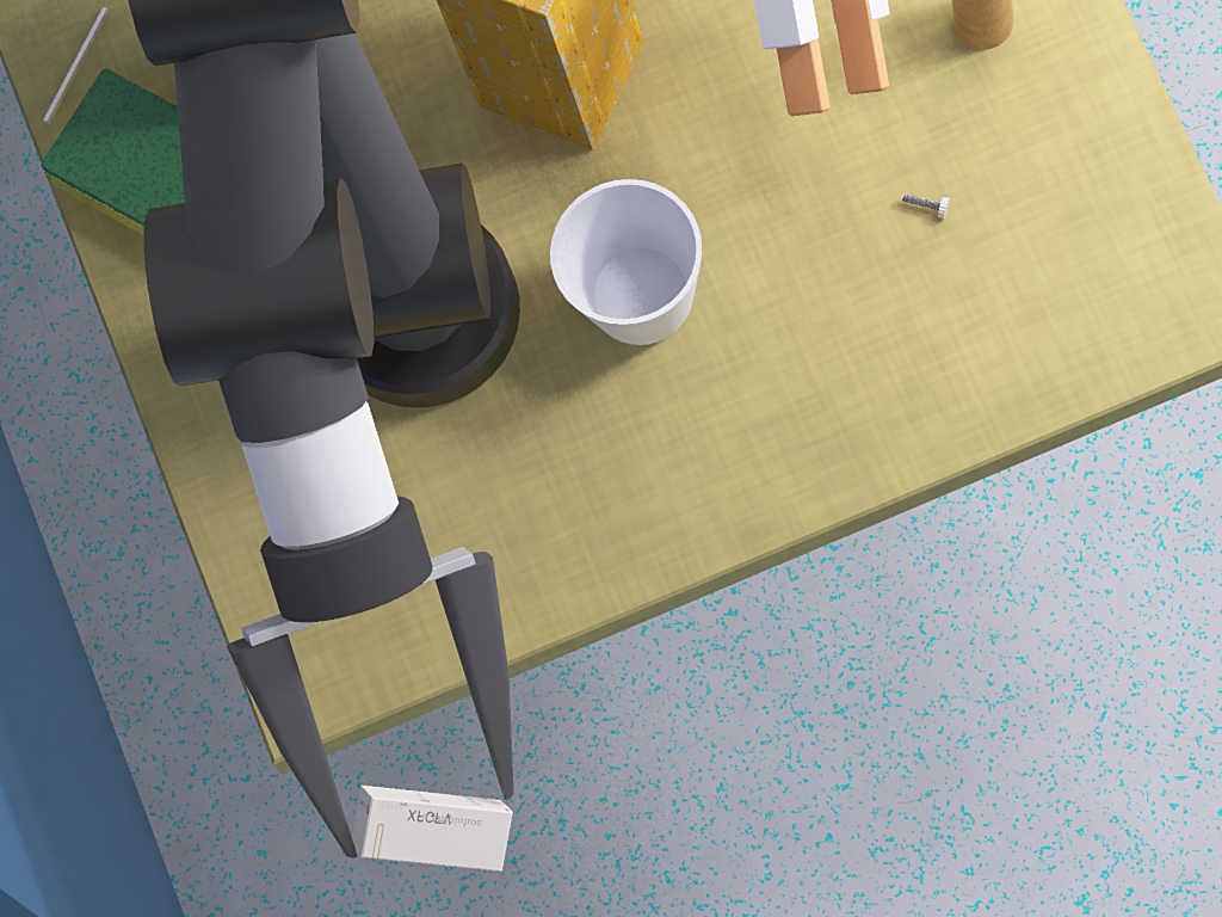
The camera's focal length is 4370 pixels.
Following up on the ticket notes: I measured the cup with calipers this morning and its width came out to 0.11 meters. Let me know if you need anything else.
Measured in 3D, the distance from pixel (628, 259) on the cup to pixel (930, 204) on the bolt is 0.22 meters.
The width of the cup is 0.11 meters.
